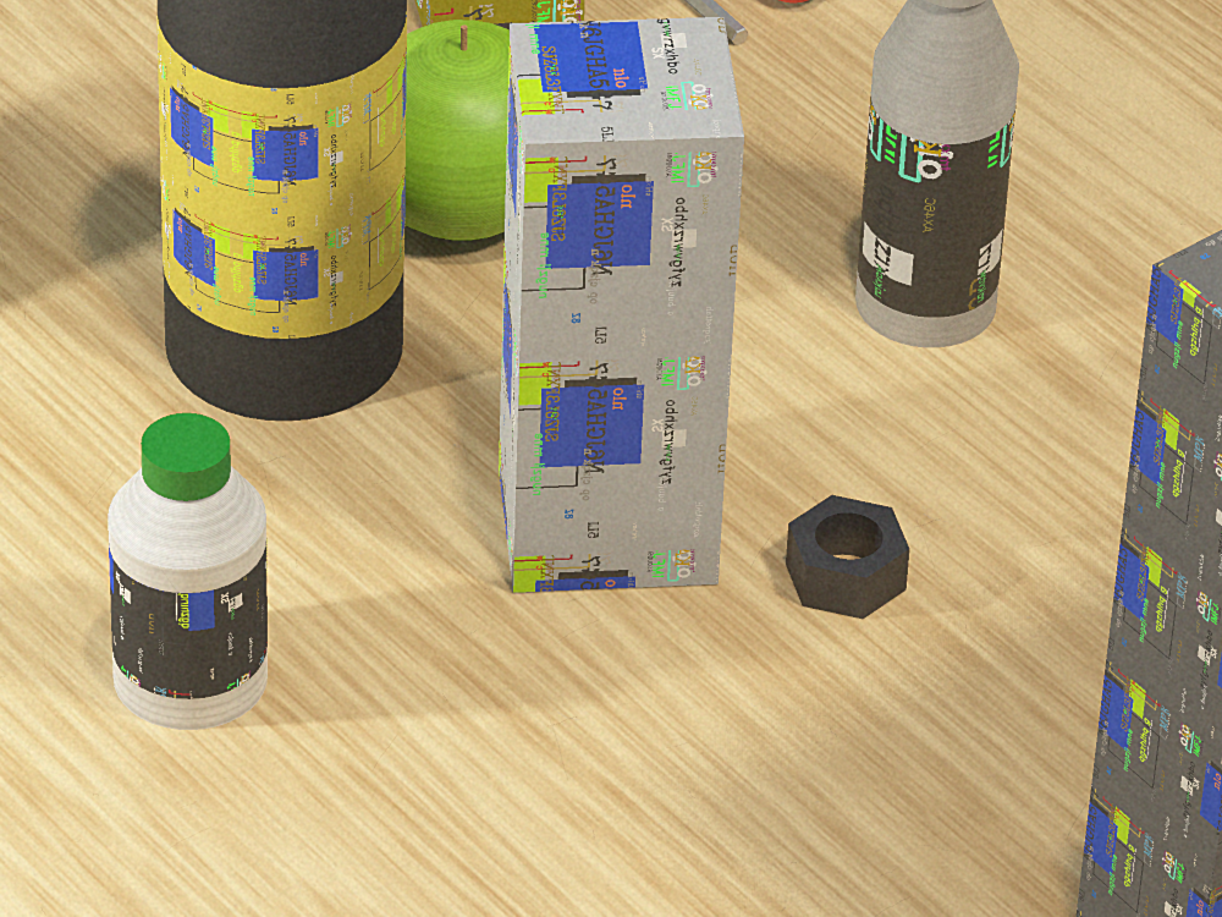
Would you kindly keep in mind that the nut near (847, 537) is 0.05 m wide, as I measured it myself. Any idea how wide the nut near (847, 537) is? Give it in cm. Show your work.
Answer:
Actual size = 5.0 cm, as given
No estimate is needed, so the answer is 5.0 cm.
